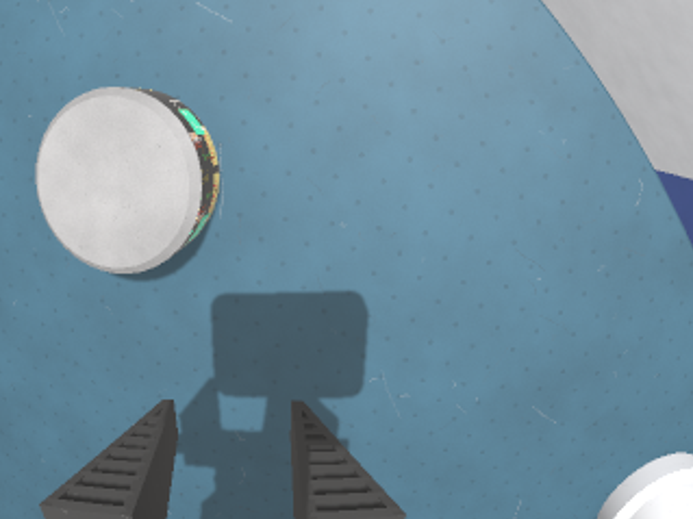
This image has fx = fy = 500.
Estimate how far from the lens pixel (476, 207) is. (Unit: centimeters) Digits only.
23
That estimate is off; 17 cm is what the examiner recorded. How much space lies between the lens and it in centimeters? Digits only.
17
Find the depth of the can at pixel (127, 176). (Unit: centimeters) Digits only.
14.5
